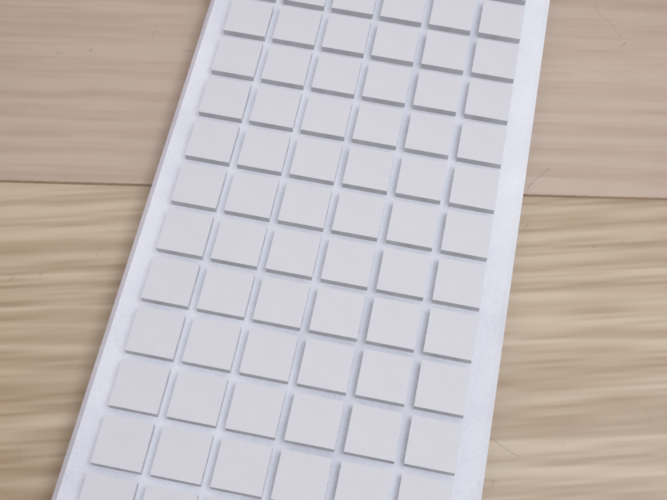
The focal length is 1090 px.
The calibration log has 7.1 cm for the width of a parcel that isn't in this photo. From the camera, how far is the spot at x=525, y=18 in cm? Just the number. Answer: 42.1
